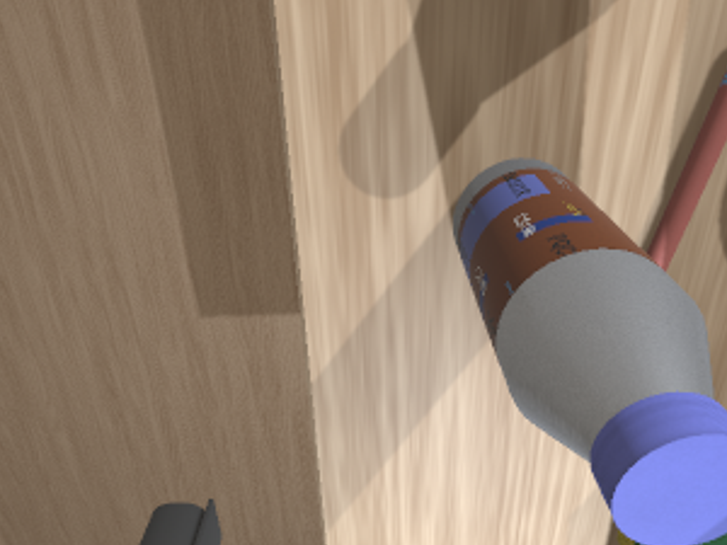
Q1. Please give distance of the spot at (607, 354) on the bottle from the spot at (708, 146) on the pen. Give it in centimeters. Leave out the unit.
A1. 13.8

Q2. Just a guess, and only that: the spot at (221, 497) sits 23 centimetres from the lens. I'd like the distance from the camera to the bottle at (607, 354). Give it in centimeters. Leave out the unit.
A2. 13

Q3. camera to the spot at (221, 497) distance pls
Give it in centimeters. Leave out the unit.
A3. 125.3

